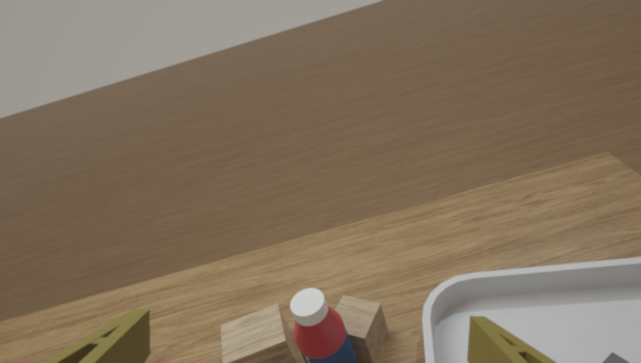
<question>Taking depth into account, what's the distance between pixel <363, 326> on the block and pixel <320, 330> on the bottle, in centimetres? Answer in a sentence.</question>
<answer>I'd say 7.1 cm.</answer>
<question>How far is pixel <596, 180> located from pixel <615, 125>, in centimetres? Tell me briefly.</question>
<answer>Around 142.2 cm.</answer>
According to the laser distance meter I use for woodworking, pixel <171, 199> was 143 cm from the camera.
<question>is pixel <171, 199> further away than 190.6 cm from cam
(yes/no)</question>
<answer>no</answer>
